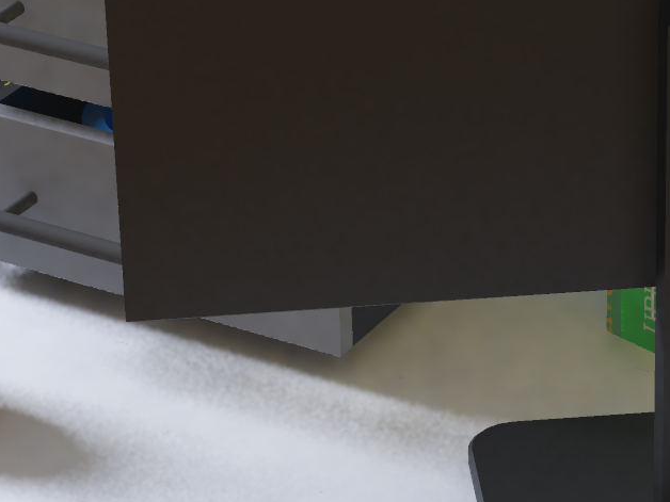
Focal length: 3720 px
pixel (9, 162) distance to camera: 199cm.
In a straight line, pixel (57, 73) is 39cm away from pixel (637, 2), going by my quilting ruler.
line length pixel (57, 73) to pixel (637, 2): 39cm.
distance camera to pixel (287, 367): 196cm.
